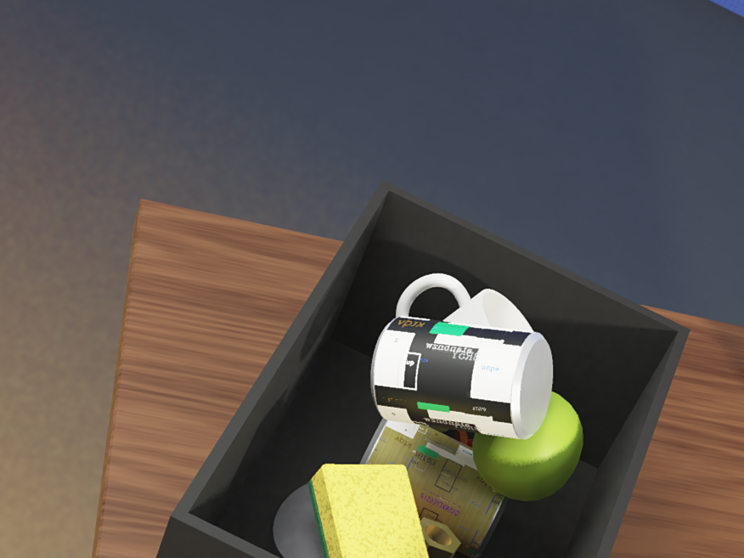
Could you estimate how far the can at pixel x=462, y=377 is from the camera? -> 1.23 metres
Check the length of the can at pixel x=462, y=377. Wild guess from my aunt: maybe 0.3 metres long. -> 0.12 metres
